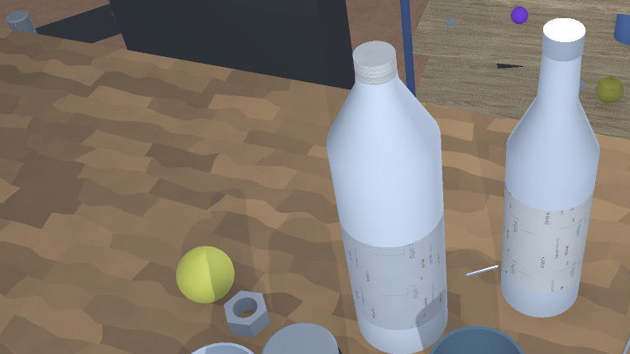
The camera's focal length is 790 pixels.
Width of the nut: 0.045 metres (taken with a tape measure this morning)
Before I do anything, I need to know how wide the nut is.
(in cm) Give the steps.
Real size = 4.5 cm (given)
Answer: 4.5 cm
